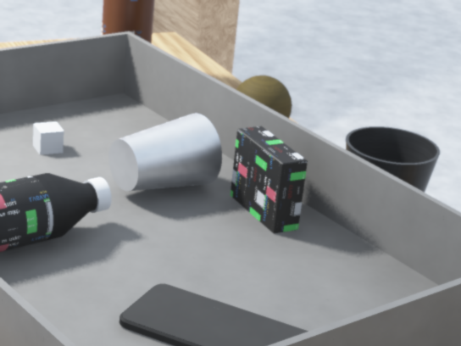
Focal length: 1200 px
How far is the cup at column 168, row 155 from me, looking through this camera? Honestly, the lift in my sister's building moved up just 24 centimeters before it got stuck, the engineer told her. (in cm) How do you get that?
True span ≈ 10.7 cm
Endpoints: (109, 157), (221, 147)
Span in the image = √((221 - 109)² + (157 - 147)²) = 112 px
Depth = focal length · true span / span in the image = 1200 · 10.7 / 112 = 114.6 cm
